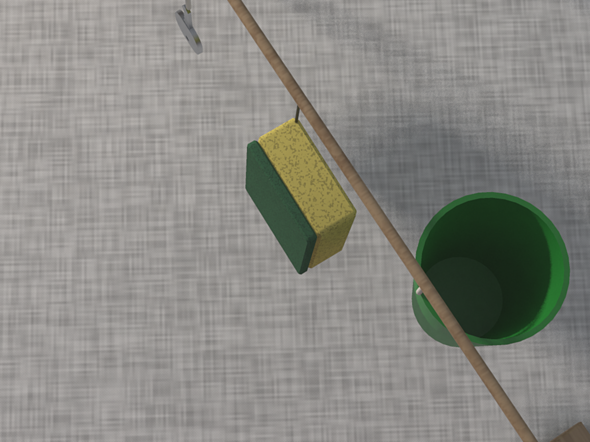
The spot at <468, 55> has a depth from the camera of 90 cm.
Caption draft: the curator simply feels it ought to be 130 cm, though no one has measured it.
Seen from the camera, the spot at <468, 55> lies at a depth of 90 cm.
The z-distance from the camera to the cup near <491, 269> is 75.8 cm.
